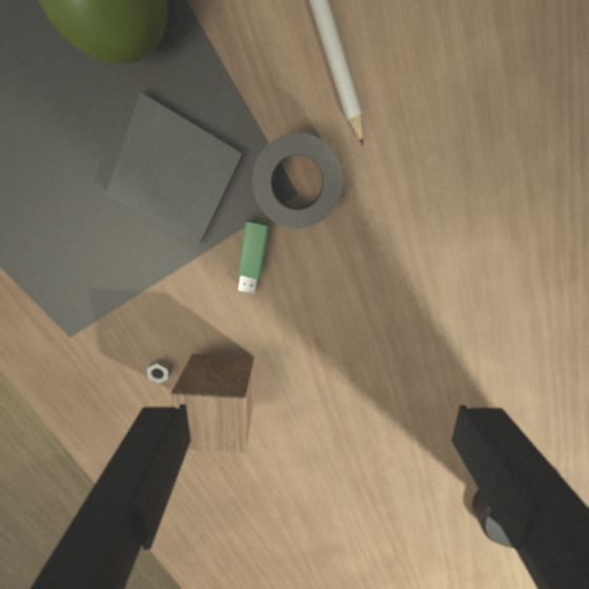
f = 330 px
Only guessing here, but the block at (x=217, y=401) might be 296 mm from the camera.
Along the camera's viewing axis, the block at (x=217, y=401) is 219 mm out.
